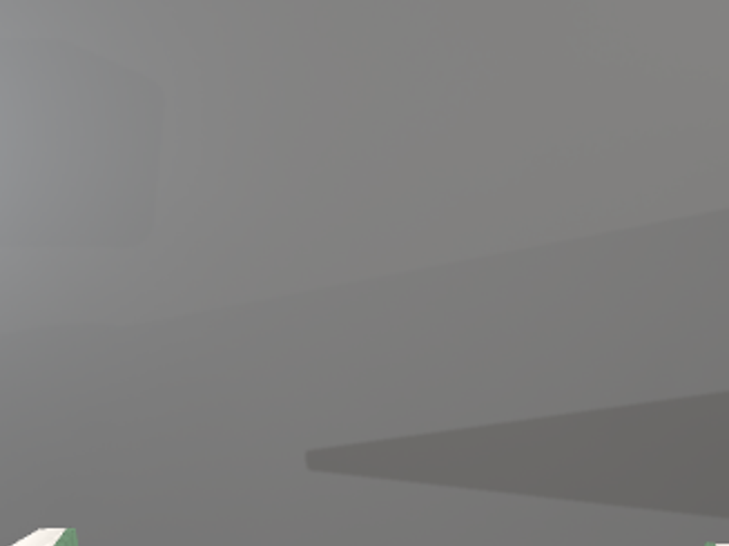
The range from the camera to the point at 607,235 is 10 cm.
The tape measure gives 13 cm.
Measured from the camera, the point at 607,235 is 13 cm away.
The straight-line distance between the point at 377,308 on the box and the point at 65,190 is 7 cm.
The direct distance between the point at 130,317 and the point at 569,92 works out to 10 cm.
